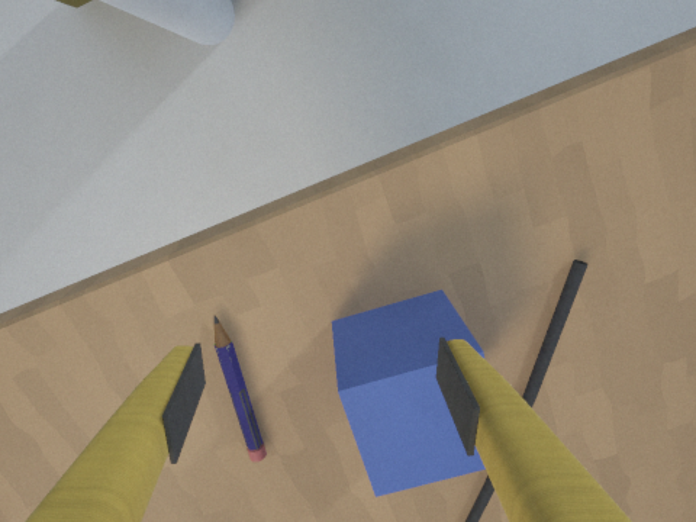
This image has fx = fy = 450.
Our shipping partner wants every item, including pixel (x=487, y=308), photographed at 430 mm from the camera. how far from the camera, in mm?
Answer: 228 millimeters
